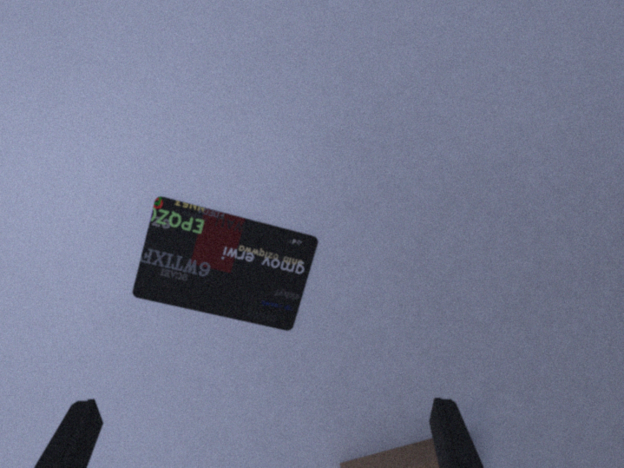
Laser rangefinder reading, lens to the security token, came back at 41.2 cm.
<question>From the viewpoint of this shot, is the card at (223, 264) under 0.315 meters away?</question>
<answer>yes</answer>
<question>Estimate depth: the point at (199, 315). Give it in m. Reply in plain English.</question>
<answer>Roughly 0.273 meters from the viewpoint.</answer>
